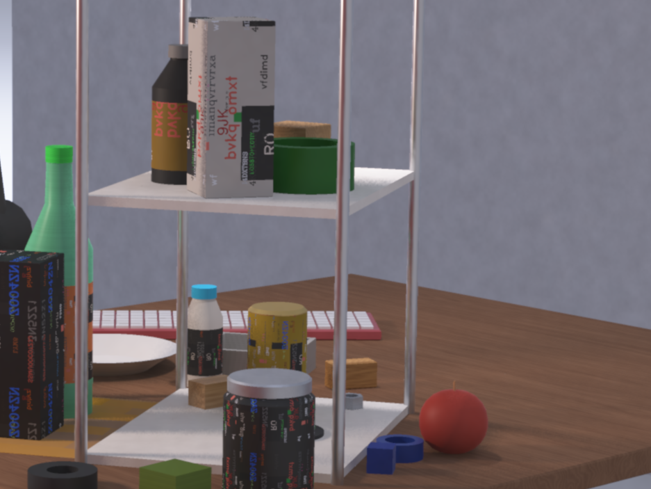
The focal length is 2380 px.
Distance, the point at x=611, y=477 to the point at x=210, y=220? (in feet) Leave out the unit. 16.1
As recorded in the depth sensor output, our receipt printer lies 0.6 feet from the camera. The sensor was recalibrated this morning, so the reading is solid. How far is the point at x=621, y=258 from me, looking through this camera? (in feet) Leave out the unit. 20.6
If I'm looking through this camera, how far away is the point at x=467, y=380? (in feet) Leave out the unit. 9.5
